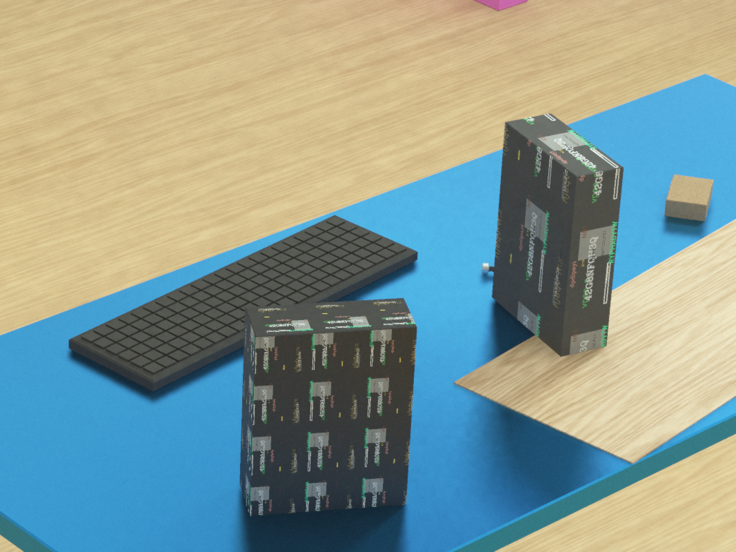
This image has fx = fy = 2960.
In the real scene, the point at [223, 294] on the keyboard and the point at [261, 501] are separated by 0.4 metres, point to point.
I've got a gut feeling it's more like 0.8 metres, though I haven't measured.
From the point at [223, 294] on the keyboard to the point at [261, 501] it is 0.4 metres.
